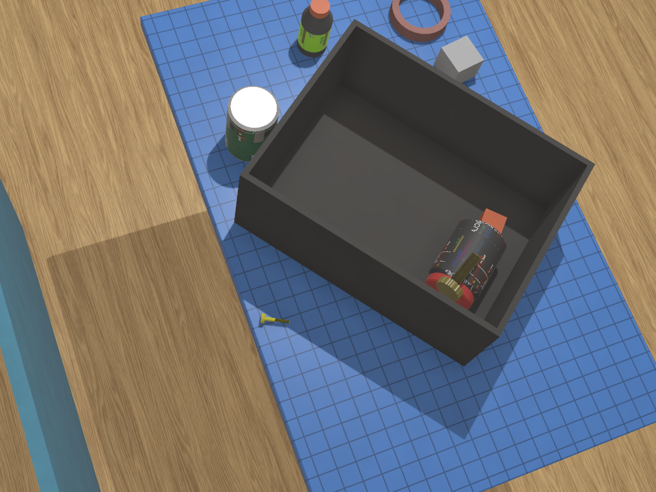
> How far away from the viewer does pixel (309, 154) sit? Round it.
145 centimetres.
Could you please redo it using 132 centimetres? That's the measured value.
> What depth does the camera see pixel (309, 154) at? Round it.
132 centimetres.
